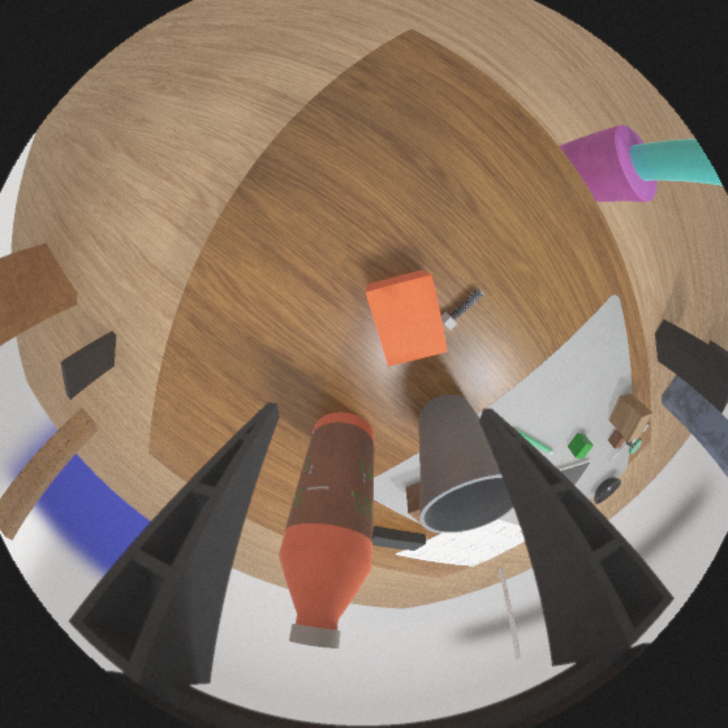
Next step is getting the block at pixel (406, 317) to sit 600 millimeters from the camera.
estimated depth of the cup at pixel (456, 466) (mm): 142
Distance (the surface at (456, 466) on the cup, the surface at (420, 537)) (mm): 316
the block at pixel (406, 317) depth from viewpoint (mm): 161
